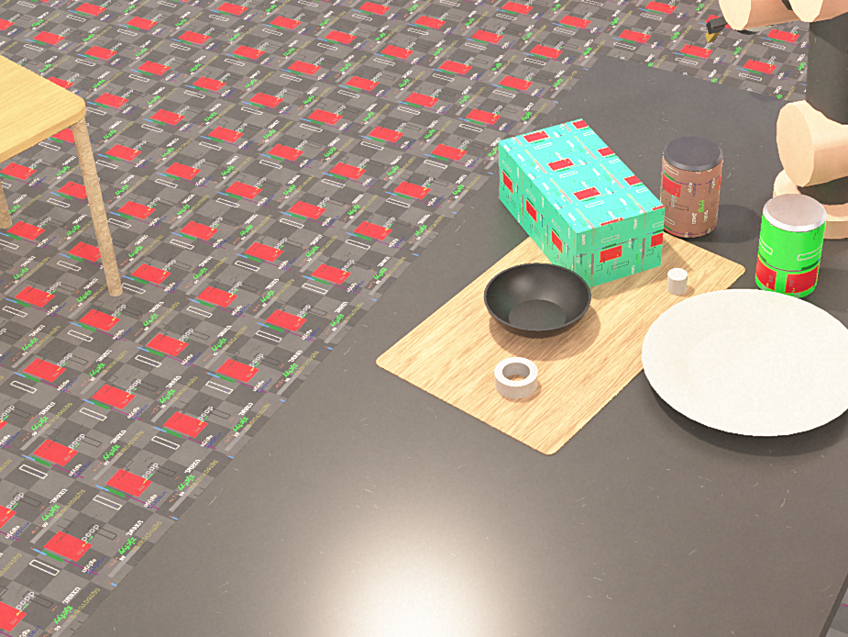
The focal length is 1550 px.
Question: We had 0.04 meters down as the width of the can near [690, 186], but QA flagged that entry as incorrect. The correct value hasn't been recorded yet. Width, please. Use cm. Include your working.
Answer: Distance from the camera ≈ 191.9 cm
Edges: (661, 184), (719, 190)
Size in the image = √((719 - 661)² + (190 - 184)²) = 58 px
True size = distance from the camera × size in the image / focal length = 191.9 × 58 / 1550 = 7.2 cm
